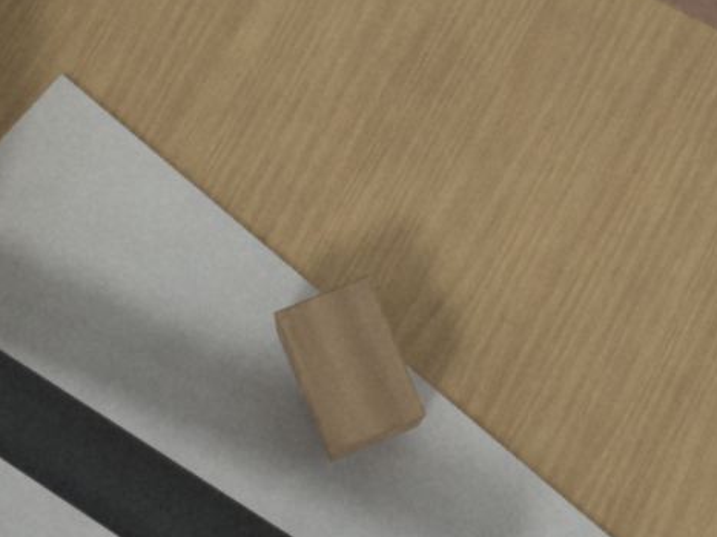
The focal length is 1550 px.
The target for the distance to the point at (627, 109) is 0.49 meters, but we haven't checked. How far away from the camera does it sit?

0.438 meters

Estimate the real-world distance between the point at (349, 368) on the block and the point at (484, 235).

0.067 meters

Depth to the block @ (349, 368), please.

0.385 meters

